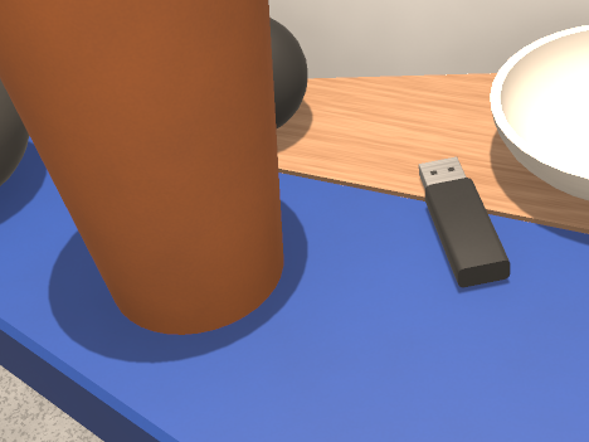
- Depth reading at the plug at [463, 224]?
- 274 mm
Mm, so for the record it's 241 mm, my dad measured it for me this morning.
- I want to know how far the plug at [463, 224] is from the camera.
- 241 mm
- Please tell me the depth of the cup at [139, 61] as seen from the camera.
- 179 mm
